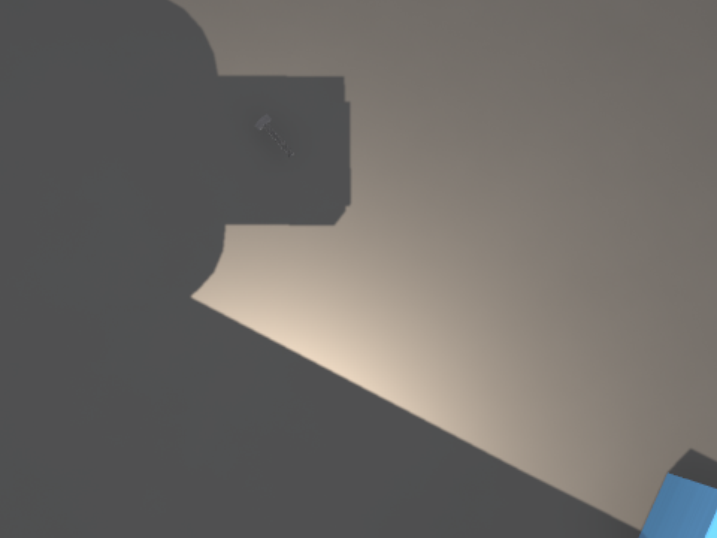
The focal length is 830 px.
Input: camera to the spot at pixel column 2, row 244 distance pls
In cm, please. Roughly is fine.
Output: 33 centimetres.
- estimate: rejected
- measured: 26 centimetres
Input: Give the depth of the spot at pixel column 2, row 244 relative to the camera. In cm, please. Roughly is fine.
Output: 26 centimetres.
